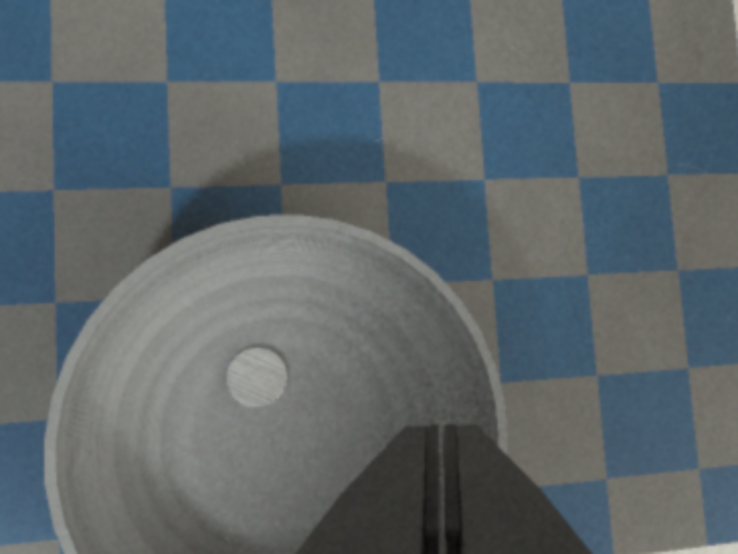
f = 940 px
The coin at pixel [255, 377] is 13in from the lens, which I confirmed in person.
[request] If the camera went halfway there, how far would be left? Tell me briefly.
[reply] It works out to 6.5in.
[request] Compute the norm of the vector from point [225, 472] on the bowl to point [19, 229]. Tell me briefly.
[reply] I get 4.2in.
